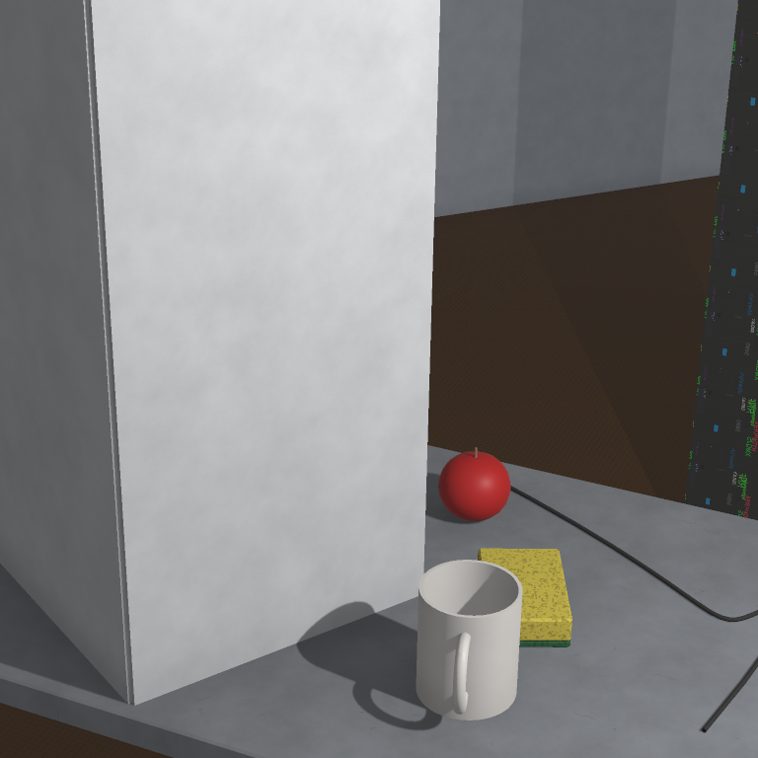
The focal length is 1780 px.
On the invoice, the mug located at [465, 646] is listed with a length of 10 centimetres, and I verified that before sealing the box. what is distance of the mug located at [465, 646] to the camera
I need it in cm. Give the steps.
Physical size = 10.0 cm (as stated)
Endpoints: (466, 720), (471, 560)
Size in the image = √((471 − 466)² + (720 − 560)²) = 160 px
Depth = focal length × physical size / size in the image = 1780 × 10.0 / 160 = 111.2 cm
